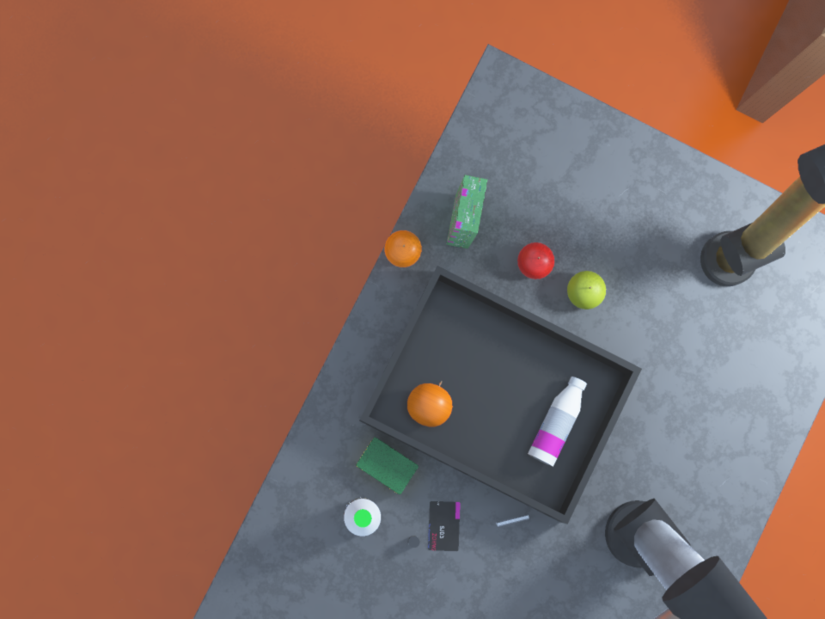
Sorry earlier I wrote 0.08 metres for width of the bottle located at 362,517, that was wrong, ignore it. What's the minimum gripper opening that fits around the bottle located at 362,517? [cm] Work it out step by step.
Depth ≈ 237.7 cm
Opposite edges: (344, 516), (380, 516)
Apparent span = 380 - 344 = 36 px
Focal length ≈ 1410 px
Actual span = depth × apparent span / focal length = 237.7 × 36 / 1410 = 6.1 cm
